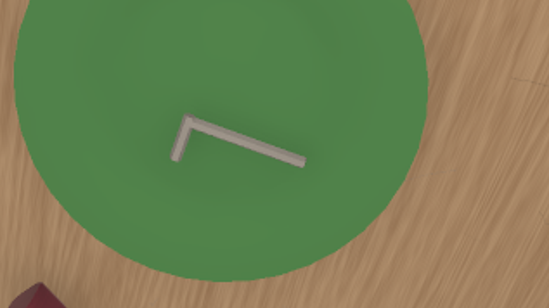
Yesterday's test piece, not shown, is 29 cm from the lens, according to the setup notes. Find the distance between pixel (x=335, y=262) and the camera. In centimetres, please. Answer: I'd say 36.5 cm.
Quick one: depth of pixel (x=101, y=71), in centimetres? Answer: Somewhere near 31.9 cm.
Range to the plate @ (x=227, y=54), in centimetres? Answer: Close to 31.8 cm.
